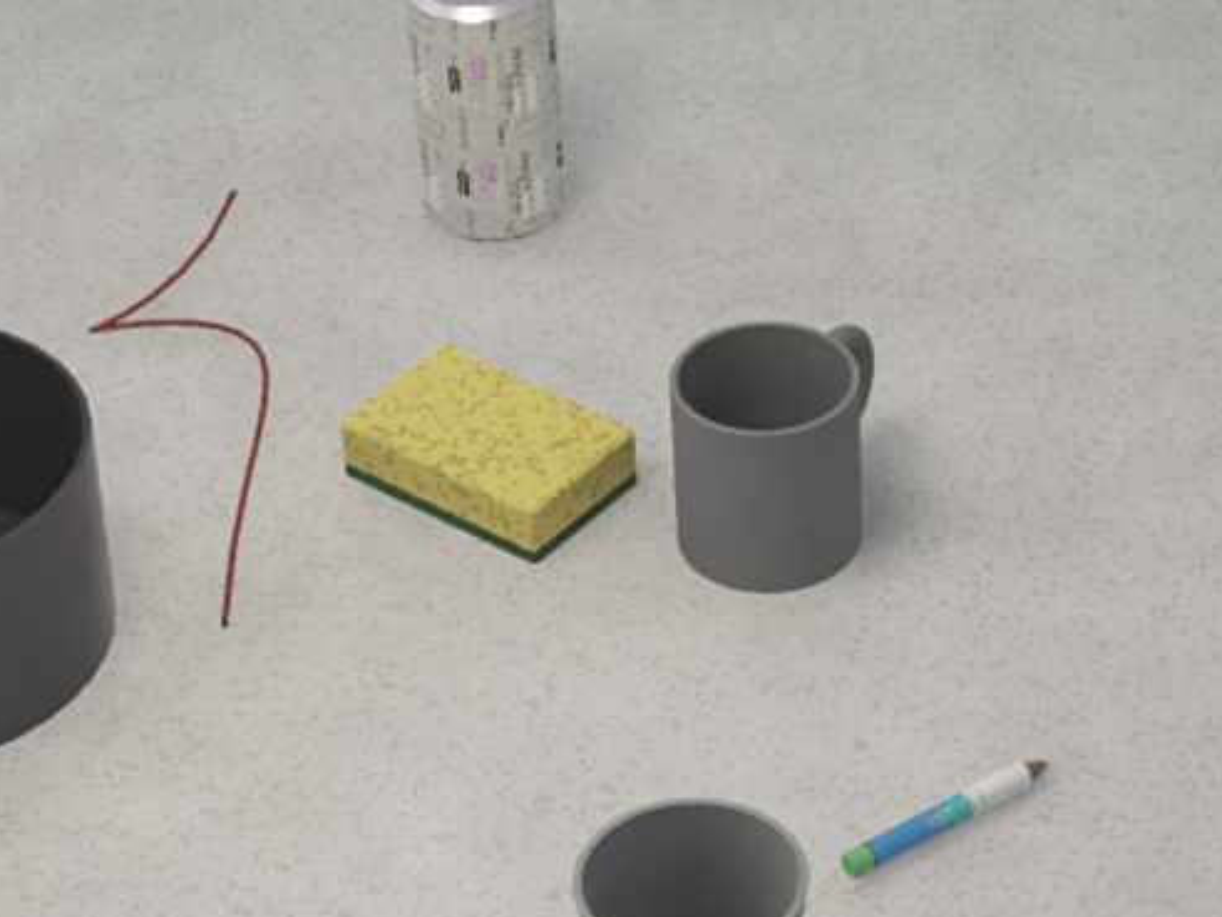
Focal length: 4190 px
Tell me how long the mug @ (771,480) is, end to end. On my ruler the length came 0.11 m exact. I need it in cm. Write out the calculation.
True size: about 11.0 cm, as given
Answer: 11.0 cm
